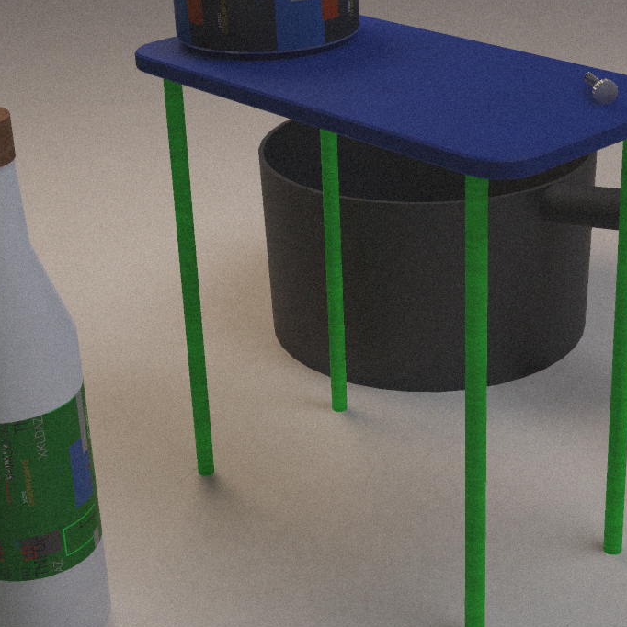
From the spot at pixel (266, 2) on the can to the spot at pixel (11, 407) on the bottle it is 0.2 m.
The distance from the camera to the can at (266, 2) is 0.61 m.
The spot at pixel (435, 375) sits 0.8 m from the camera.
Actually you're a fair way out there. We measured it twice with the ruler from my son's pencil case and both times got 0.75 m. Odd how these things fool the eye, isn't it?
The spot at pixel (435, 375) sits 0.75 m from the camera.
